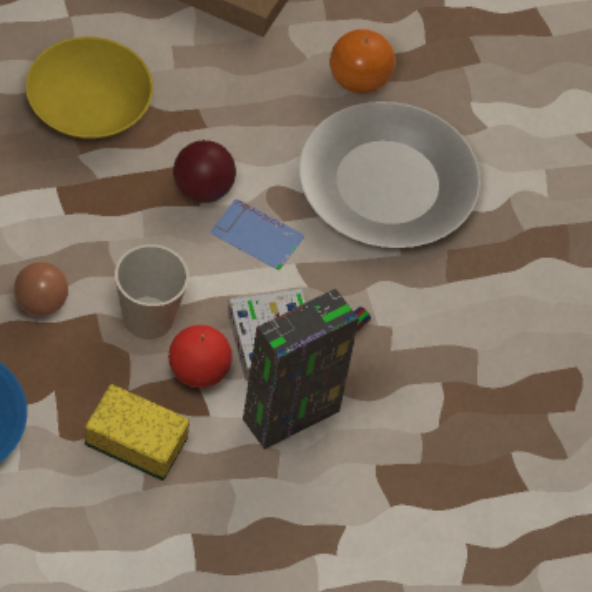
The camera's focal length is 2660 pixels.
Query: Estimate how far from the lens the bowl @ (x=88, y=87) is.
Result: 9.6 feet
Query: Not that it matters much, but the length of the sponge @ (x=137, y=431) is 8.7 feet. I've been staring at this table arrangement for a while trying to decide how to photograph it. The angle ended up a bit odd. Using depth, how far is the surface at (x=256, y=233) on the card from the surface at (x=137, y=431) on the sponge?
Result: 1 foot
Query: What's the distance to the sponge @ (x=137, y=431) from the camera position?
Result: 8.7 feet
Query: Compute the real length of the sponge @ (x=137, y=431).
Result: 8.7 feet can't be right. It looks like about 0.3 feet.
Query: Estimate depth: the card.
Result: 9.3 feet
